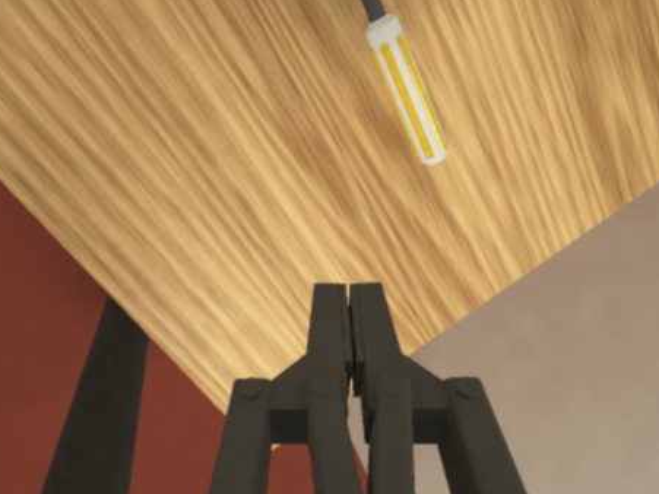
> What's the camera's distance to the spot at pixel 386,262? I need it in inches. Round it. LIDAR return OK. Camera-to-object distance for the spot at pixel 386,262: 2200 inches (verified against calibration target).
About 11 inches, going by the photo. Is 2200 inches a typo?
